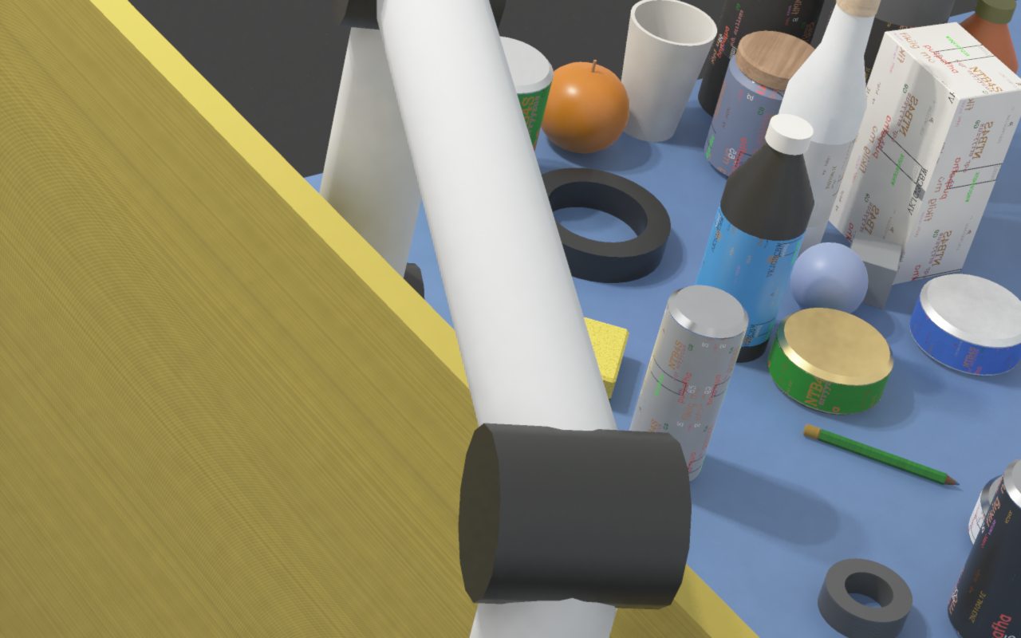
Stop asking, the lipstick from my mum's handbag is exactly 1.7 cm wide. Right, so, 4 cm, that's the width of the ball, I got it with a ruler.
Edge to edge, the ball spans 4 cm.
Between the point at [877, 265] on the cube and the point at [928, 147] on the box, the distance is 7 cm.
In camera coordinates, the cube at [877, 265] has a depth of 133 cm.
